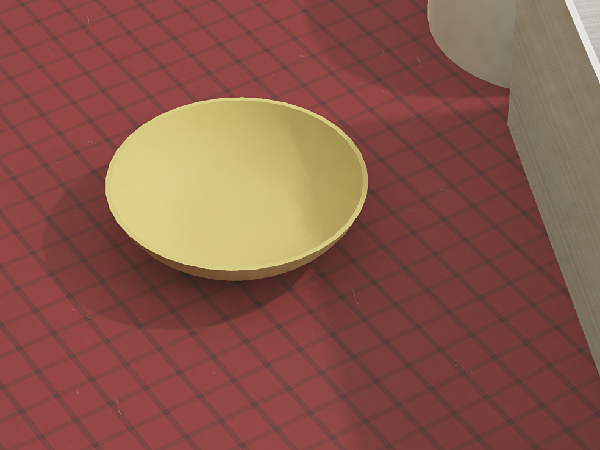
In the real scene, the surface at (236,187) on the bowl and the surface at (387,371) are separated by 0.18 metres, point to point.
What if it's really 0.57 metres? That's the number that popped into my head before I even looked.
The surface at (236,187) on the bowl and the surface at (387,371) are 0.18 metres apart.
